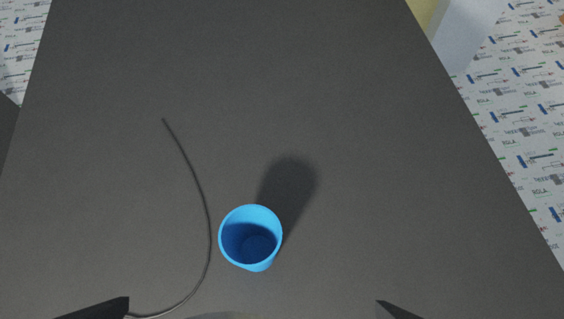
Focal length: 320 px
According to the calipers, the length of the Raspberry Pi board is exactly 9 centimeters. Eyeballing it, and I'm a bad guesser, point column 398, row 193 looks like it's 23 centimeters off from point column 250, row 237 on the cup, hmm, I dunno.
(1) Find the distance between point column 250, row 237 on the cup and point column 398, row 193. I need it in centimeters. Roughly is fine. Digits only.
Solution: 22
